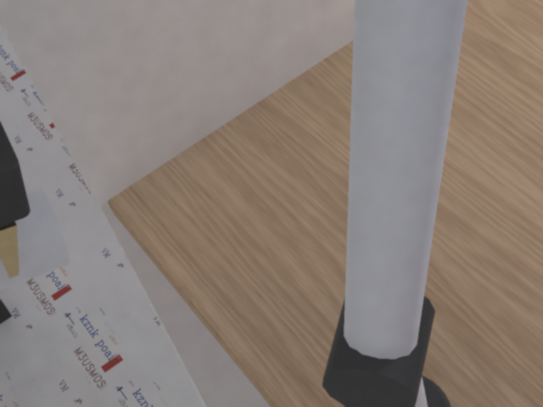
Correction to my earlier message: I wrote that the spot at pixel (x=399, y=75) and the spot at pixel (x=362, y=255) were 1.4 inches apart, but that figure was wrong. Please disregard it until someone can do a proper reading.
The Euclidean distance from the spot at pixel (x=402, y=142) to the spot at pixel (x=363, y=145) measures 1.1 inches.
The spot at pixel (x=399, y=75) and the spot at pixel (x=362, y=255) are 7.5 inches apart.
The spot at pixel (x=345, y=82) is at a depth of 51.6 inches.
